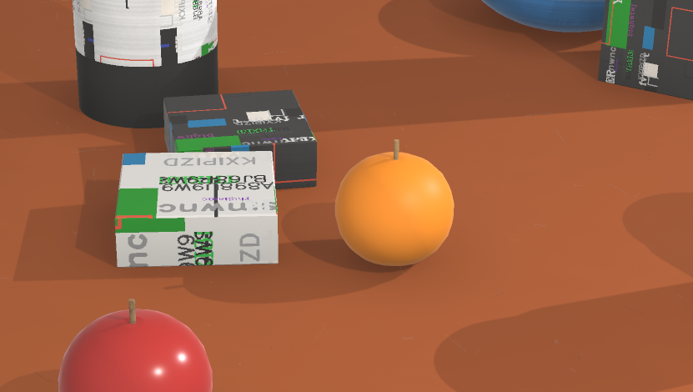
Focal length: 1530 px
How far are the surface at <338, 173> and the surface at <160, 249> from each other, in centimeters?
14.7 centimeters

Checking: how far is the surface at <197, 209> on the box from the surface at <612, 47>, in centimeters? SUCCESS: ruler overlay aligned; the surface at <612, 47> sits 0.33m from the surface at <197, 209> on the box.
33 centimeters

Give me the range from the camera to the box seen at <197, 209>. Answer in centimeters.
70.8 centimeters

